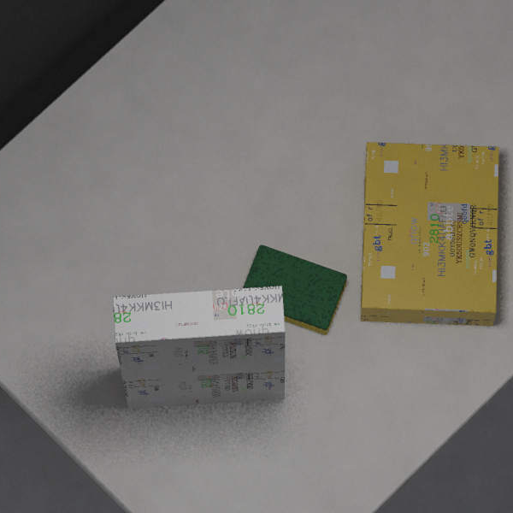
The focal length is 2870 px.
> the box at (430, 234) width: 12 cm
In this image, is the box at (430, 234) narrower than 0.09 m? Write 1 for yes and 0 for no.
0
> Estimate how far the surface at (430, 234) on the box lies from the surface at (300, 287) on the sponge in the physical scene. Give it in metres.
0.13 m.
